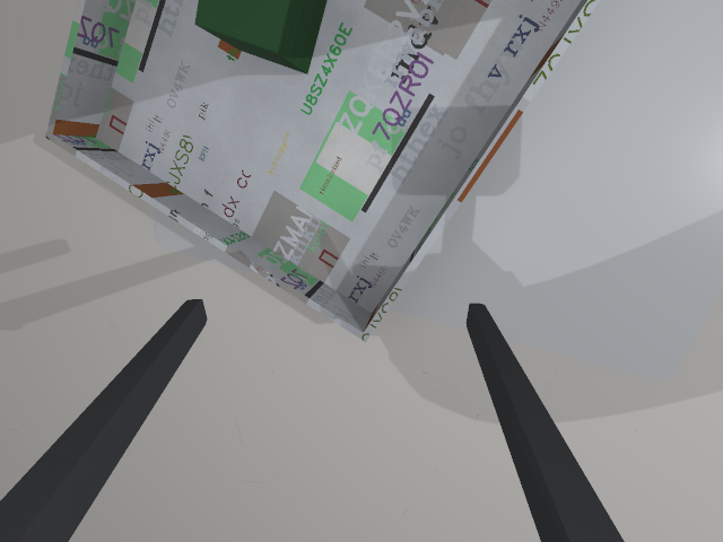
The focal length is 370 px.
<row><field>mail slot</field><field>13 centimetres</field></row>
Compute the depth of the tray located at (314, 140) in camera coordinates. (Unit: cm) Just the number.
21.7
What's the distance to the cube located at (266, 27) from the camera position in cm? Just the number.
16.6
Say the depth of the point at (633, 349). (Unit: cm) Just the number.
21.7
